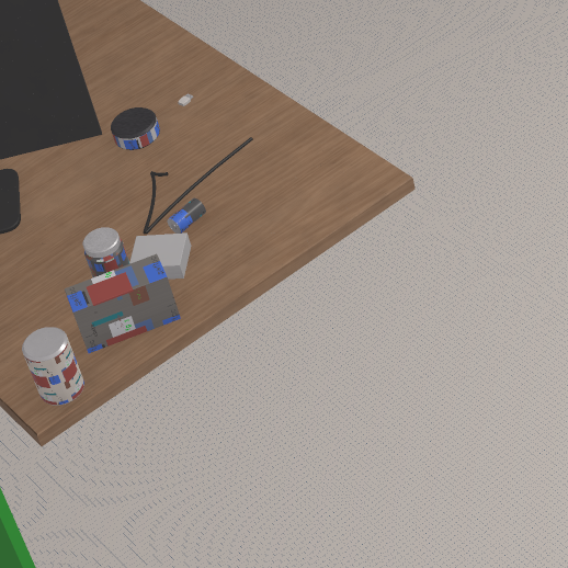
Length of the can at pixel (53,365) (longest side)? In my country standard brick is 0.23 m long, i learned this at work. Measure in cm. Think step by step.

Distance ≈ 327.3 cm
Opposite edges: (38, 329), (67, 401)
Size in the image = √((67 − 38)² + (401 − 329)²) = 78 px
Focal length ≈ 2080 px
Actual size = distance × size in the image / focal length = 327.3 × 78 / 2080 = 12.3 cm
